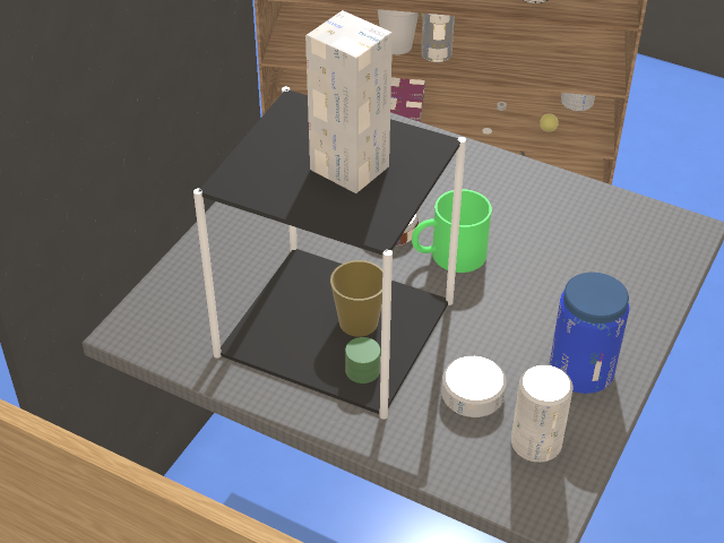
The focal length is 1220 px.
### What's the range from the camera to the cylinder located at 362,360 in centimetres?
~162 centimetres

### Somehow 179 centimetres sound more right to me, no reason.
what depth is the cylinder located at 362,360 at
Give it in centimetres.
~162 centimetres

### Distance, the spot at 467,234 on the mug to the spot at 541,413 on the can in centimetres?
~36 centimetres

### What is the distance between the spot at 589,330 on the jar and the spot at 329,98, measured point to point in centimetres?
~45 centimetres

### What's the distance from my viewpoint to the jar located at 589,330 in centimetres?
~156 centimetres

